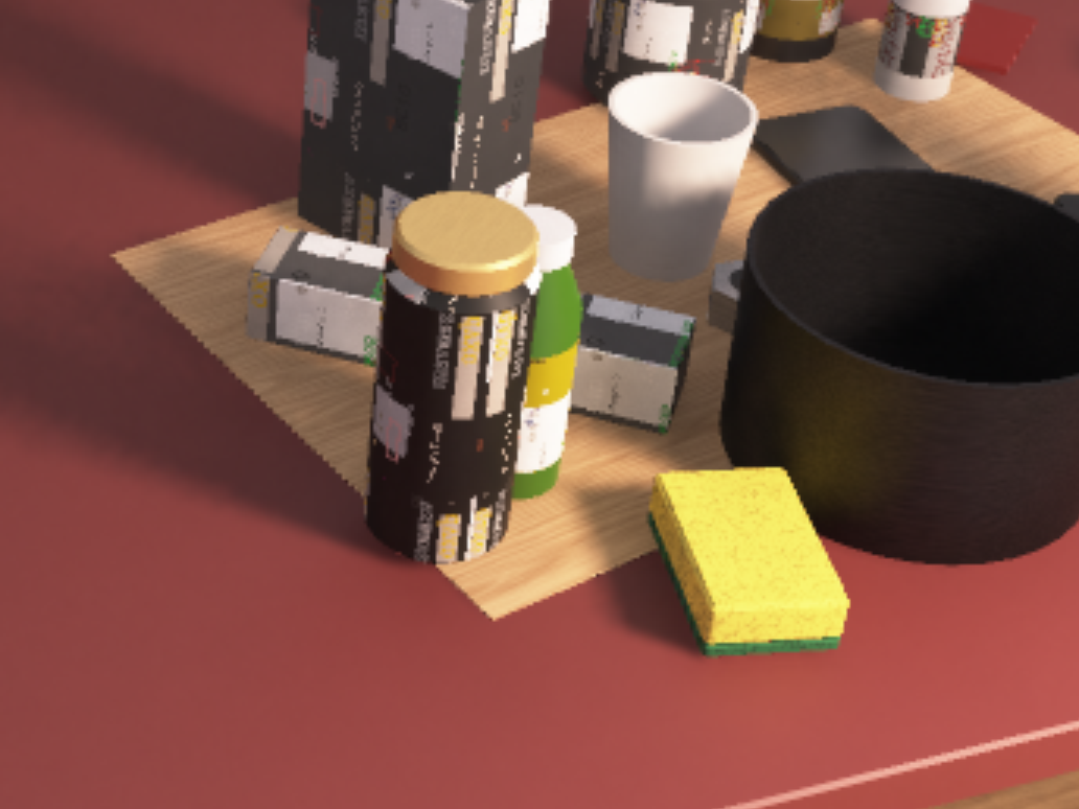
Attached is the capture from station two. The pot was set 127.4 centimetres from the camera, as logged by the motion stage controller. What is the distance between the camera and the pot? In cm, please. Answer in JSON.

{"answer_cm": 127.4}

